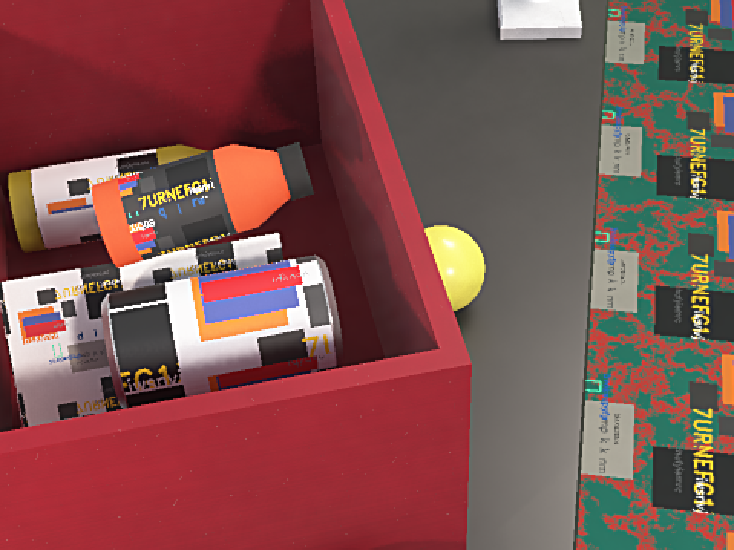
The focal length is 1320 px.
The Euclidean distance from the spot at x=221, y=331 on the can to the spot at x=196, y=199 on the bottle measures 8 centimetres.
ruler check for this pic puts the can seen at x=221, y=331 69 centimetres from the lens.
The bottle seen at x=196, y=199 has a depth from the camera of 72 centimetres.
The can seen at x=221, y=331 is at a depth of 69 centimetres.
